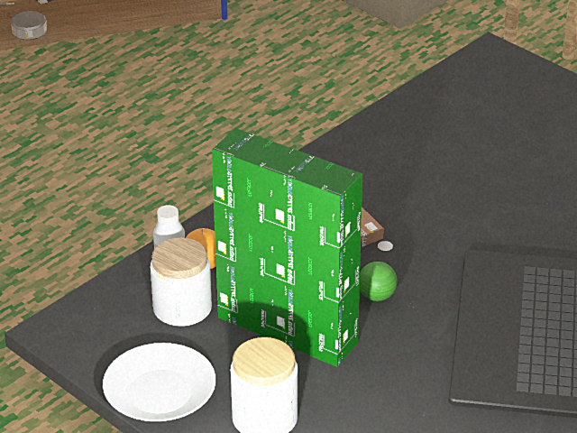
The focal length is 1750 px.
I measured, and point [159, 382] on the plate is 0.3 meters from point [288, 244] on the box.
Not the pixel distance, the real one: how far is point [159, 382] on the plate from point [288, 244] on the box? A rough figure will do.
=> 0.3 meters
